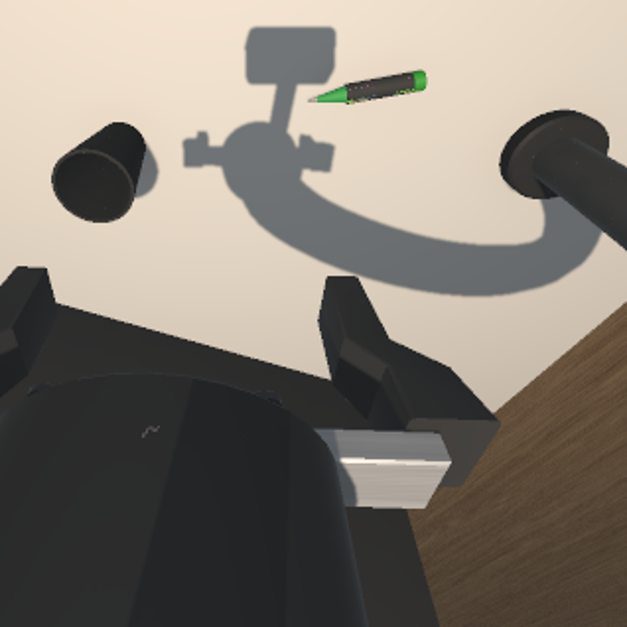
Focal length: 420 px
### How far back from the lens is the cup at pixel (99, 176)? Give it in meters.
Depth: 0.369 m.

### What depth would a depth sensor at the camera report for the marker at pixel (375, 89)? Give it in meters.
It's roughly 0.37 m from the lens.

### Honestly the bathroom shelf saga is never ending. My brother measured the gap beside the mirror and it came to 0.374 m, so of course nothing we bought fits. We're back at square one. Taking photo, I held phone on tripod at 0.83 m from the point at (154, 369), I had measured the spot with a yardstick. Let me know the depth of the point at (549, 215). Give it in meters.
That's 0.52 m.

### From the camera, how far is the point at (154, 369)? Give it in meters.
From what you told me, 0.83 m.

